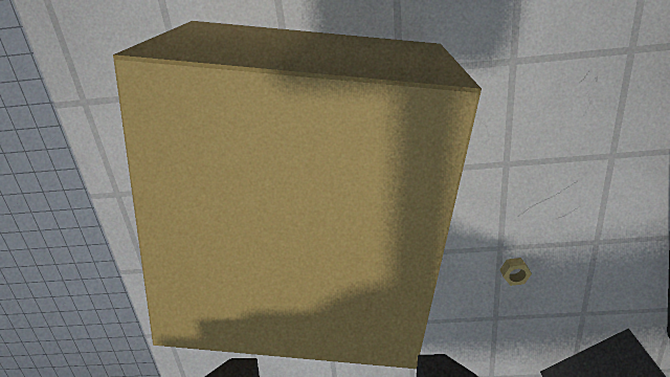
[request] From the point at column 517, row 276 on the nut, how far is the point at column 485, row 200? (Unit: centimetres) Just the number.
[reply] 3.8
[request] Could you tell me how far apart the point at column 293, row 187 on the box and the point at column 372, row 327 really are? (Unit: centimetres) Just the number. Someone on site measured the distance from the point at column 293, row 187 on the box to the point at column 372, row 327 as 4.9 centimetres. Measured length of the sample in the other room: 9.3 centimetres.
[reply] 4.9
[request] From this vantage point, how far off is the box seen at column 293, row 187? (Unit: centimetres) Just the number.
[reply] 11.2
